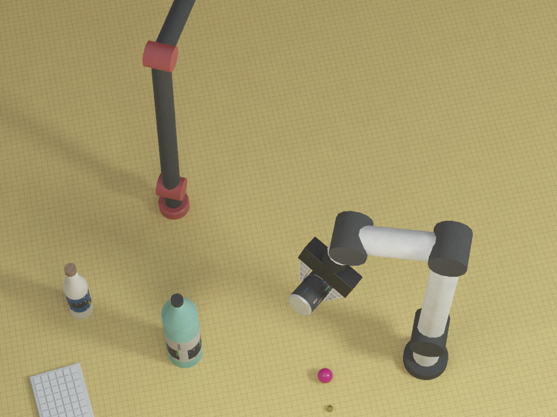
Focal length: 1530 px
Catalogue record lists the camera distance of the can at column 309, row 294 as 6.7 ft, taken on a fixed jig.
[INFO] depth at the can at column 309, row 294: 6.7 ft
